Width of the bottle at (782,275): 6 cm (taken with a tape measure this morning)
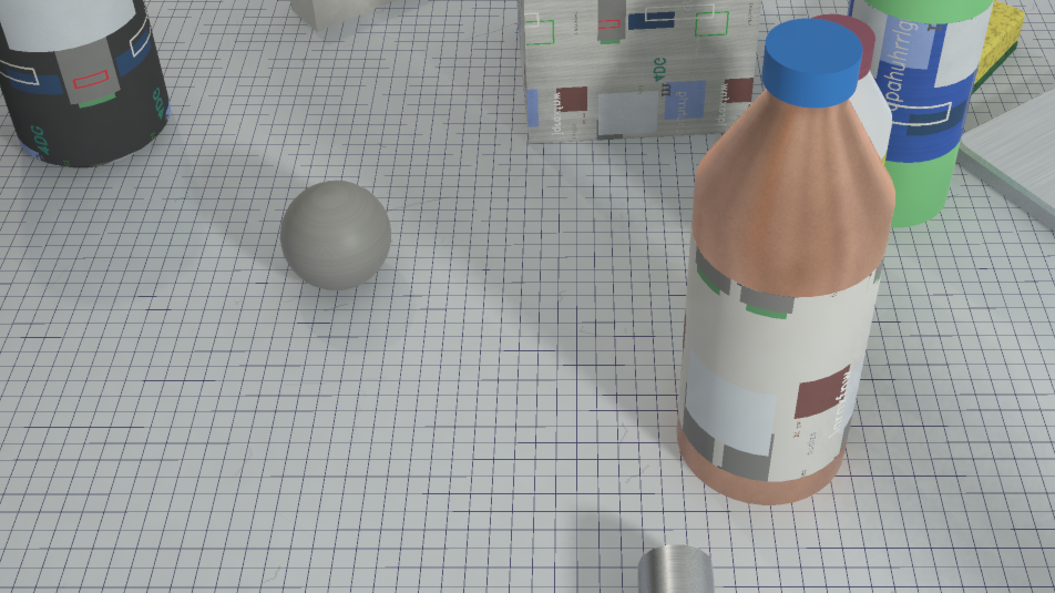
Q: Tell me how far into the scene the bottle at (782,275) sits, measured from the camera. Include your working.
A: Physical span = 6.0 cm (given)
Endpoints: (690, 242), (879, 279)
Span in the image = sqrt((879 - 690)**2 + (279 - 242)**2) = 193 px
Focal length ~ 1360 px
Depth = focal length * physical span / span in the image = 1360 * 6.0 / 193 = 42.3 cm
